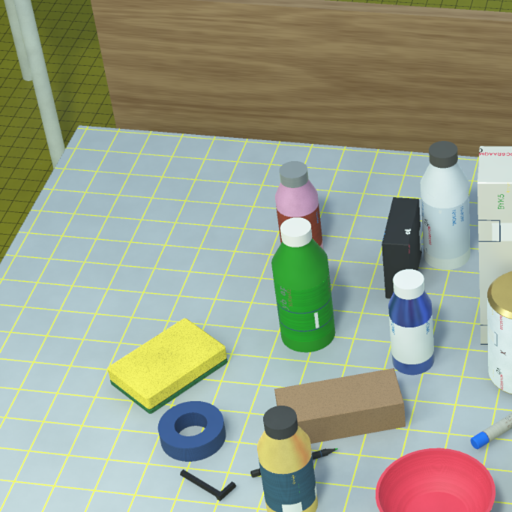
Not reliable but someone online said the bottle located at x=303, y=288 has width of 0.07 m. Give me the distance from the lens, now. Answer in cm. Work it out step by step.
True size ~ 5.6 cm
Edges: (274, 288), (330, 281)
Apparent size = sqrt((330 - 274)**2 + (288 - 281)**2) = 56 px
Focal length ~ 1630 px
Distance = focal length * true size / apparent size = 1630 * 5.6 / 56 = 163.0 cm
